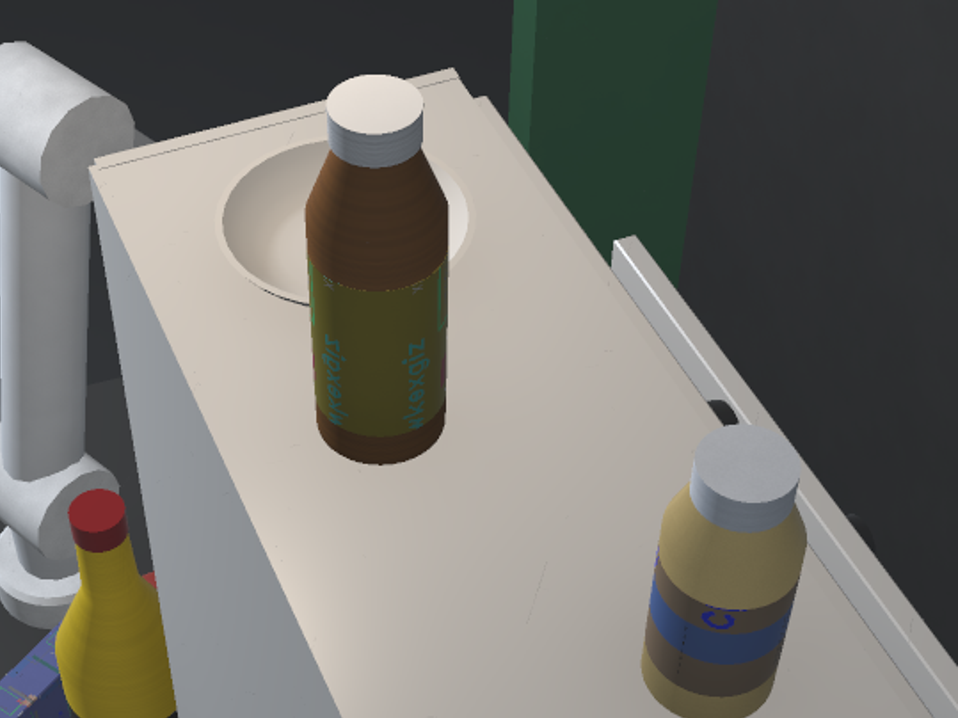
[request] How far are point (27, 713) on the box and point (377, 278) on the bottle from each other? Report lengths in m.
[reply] about 0.666 meters
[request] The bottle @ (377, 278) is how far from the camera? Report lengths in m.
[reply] about 0.598 meters
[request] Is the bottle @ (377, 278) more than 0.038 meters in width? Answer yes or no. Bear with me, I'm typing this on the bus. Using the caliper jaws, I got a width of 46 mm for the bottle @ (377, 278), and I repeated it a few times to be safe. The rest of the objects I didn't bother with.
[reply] yes
